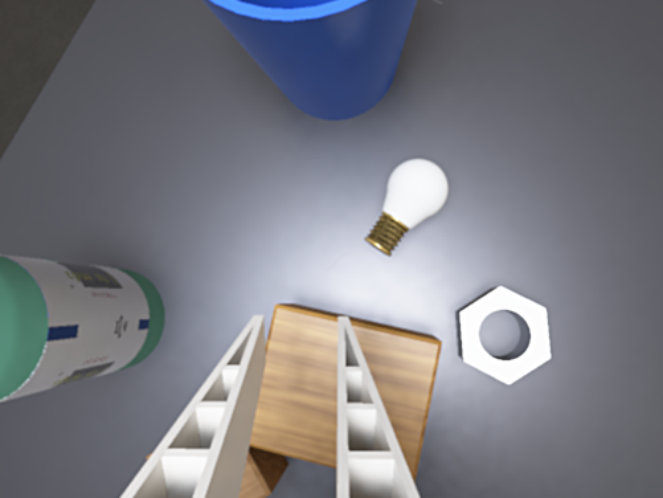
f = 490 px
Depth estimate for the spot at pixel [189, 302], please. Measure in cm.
22.2 centimeters.
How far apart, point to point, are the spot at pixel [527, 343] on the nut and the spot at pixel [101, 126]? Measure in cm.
21.6 centimeters.
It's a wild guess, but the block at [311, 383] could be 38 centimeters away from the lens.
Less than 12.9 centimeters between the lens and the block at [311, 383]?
No.
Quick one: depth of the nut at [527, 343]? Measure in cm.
19.2 centimeters.
